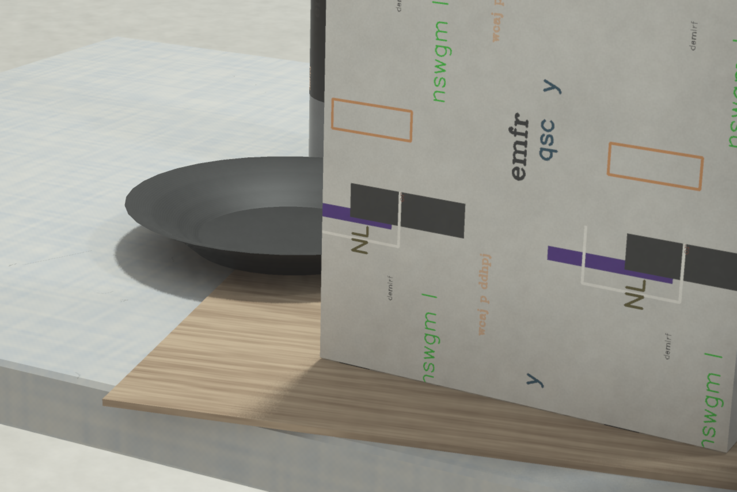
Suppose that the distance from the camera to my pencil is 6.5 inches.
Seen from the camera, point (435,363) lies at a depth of 26.1 inches.
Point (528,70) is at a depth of 24.1 inches.
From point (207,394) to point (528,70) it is 6.5 inches.
